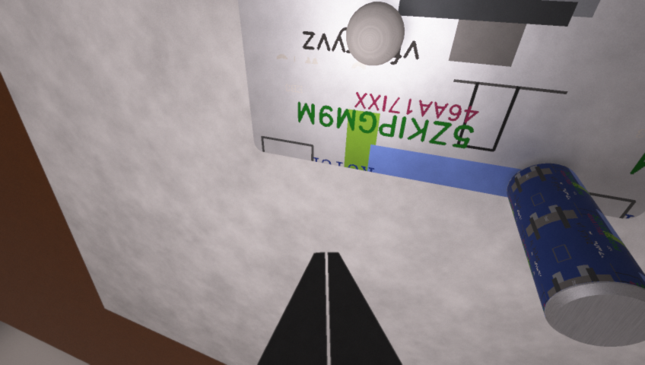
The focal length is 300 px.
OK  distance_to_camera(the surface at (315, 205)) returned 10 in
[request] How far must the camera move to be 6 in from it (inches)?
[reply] 4 in
